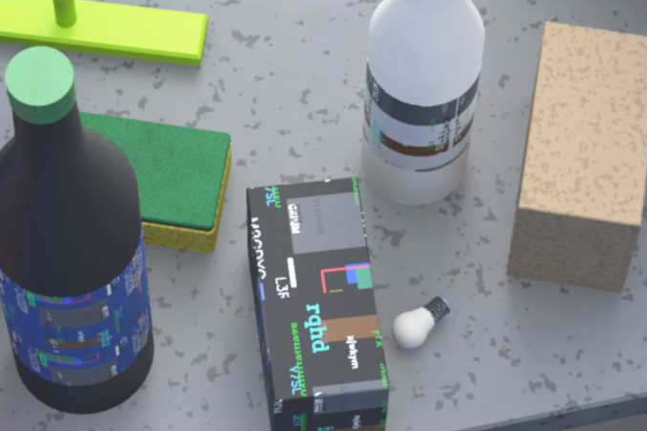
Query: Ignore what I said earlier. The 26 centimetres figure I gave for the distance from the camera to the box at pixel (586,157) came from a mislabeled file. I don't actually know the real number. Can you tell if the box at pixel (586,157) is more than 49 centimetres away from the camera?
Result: Yes
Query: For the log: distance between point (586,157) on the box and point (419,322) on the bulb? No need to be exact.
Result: 13 centimetres or so.
